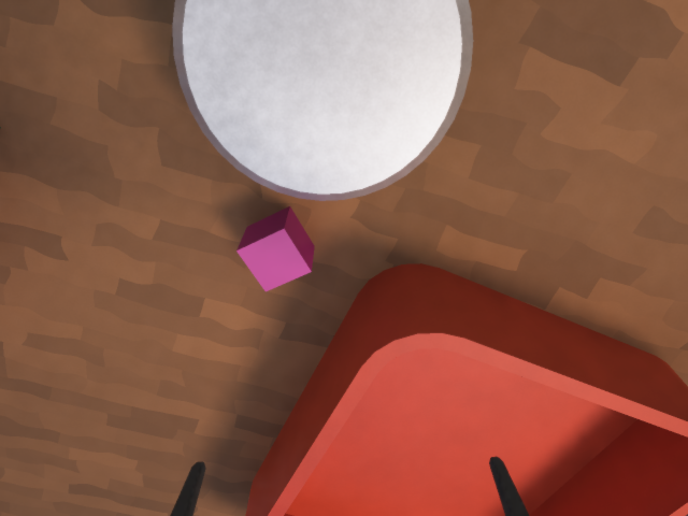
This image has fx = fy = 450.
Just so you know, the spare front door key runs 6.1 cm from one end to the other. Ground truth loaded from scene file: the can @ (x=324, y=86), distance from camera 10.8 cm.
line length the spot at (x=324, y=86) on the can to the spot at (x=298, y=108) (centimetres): 0.8
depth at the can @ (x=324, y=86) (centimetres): 10.8
